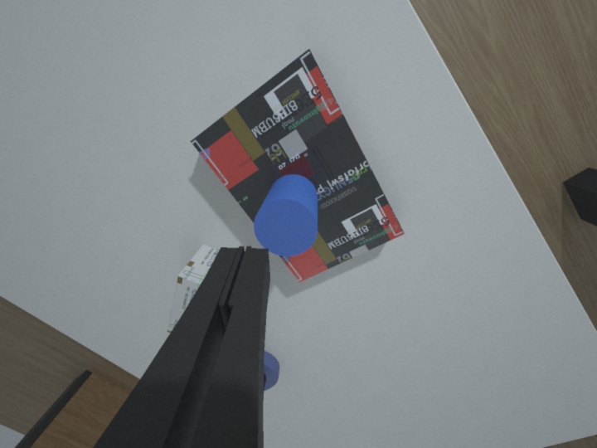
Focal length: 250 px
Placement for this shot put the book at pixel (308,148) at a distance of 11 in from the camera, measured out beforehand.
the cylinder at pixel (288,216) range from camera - 9 in
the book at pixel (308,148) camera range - 11 in
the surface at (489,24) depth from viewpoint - 43 in
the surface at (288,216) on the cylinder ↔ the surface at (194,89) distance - 8 in
